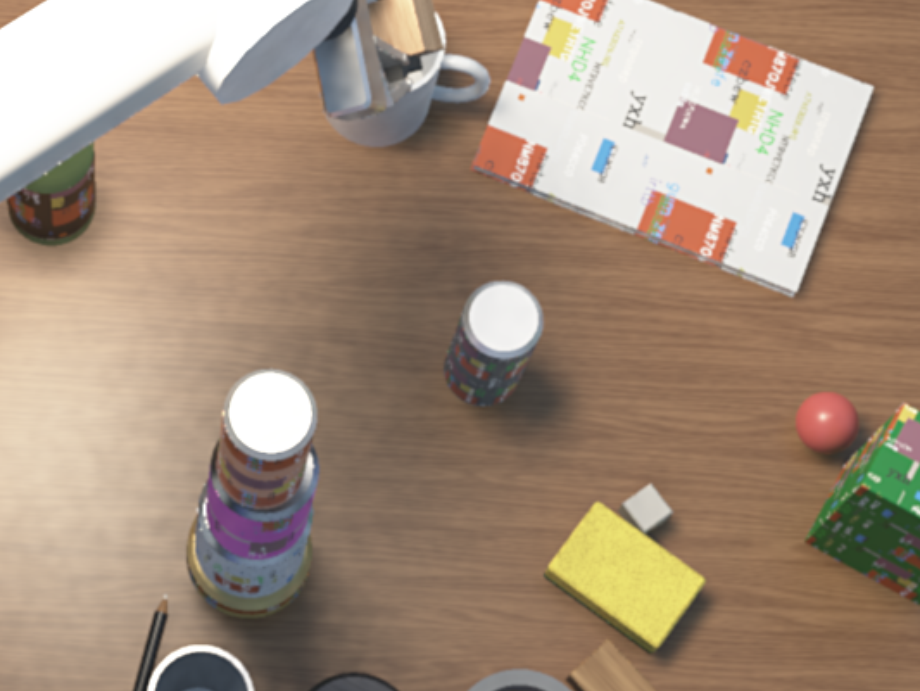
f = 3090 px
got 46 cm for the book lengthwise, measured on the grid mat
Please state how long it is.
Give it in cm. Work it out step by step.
True span ≈ 46.0 cm (given)
There's nothing to calculate: the length is 46.0 cm.
